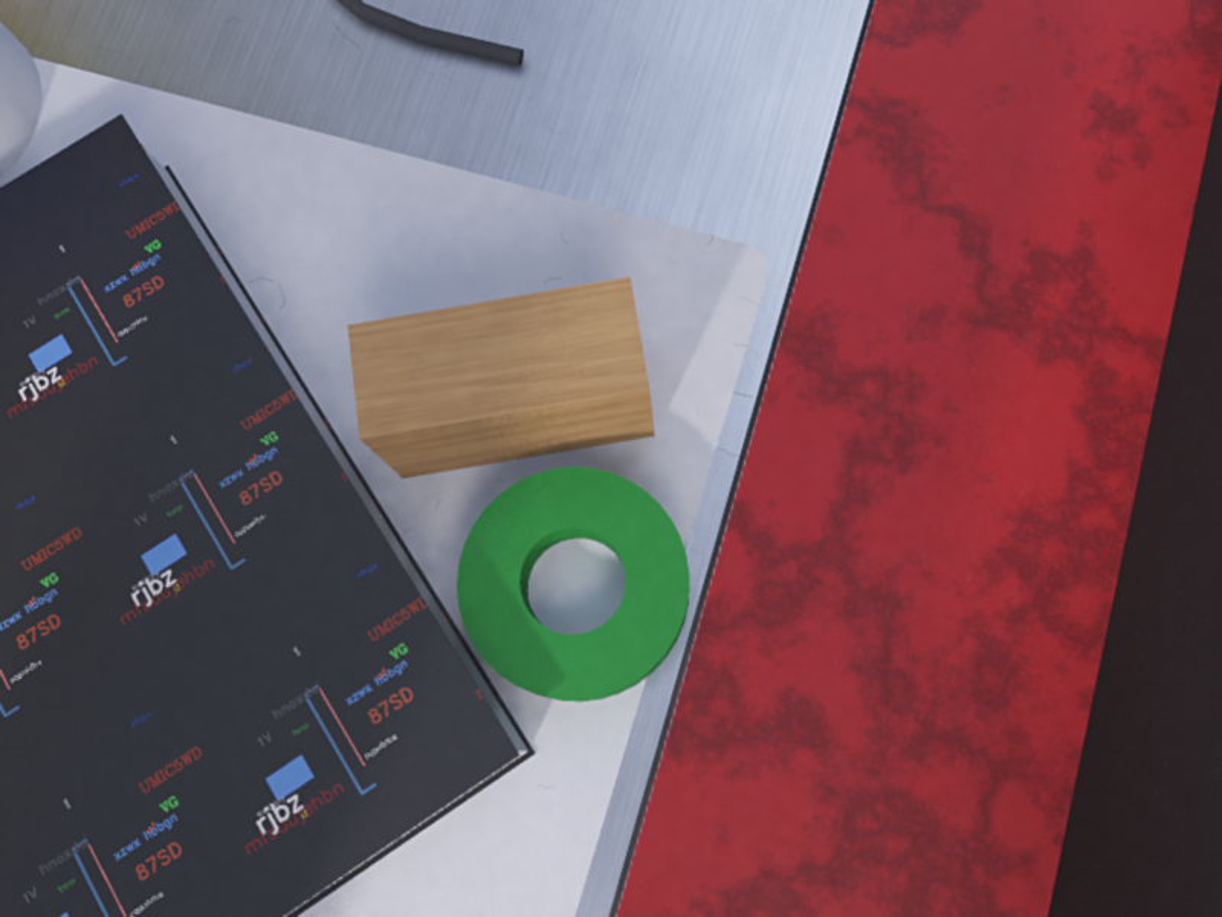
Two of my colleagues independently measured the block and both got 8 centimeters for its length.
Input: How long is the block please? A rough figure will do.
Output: 8 centimeters.
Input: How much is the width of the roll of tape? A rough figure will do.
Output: Around 7 centimeters.
